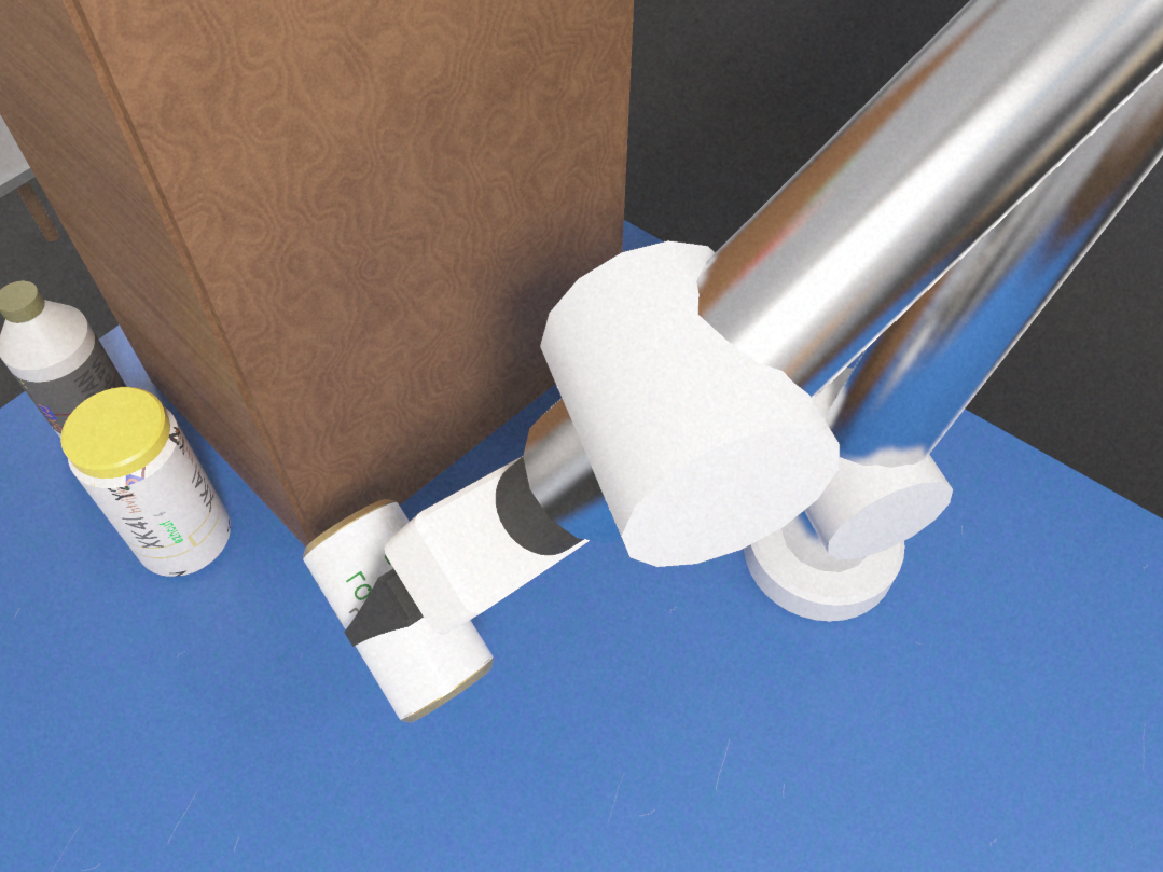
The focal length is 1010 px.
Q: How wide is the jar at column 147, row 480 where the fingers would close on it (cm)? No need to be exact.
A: 7 cm
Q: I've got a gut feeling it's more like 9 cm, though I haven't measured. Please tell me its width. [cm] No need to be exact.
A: 7 cm
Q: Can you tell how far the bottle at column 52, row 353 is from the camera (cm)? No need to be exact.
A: 76 cm
